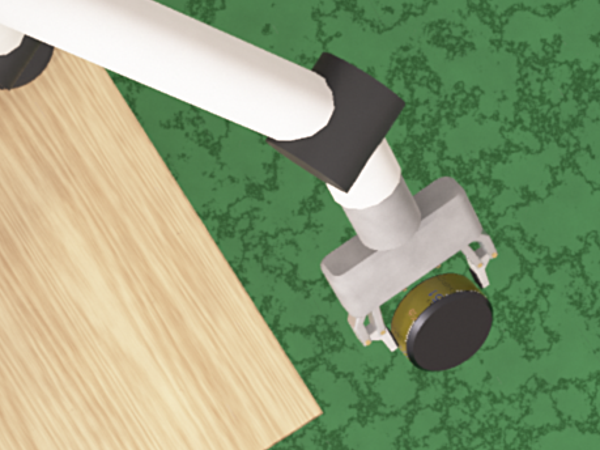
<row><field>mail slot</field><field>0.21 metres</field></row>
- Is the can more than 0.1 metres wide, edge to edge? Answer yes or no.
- No
